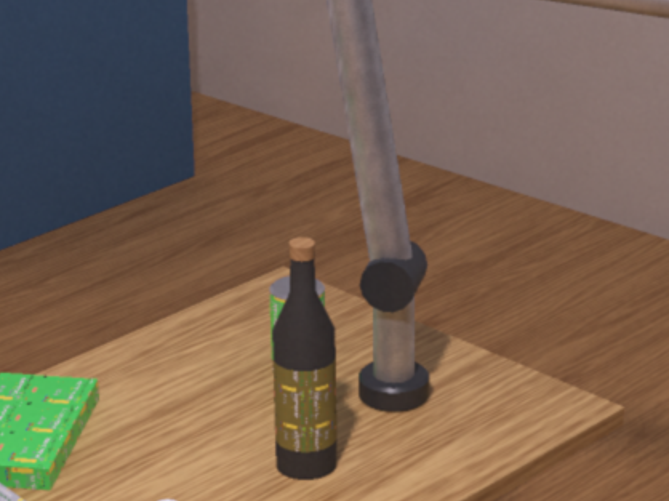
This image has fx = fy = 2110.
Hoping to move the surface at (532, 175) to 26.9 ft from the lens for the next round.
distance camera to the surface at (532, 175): 17.7 ft.
